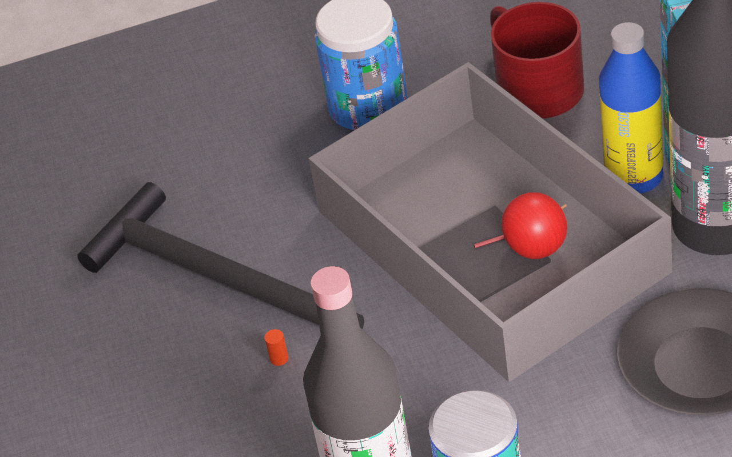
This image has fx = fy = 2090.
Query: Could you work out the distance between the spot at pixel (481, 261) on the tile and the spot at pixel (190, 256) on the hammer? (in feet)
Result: 0.9ft.
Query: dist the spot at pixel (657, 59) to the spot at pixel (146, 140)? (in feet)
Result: 1.8ft.
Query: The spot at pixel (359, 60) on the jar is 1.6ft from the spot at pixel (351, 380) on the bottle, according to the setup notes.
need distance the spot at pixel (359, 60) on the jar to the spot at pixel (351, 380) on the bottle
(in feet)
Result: 1.6ft.
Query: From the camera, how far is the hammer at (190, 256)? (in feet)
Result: 6.3ft.
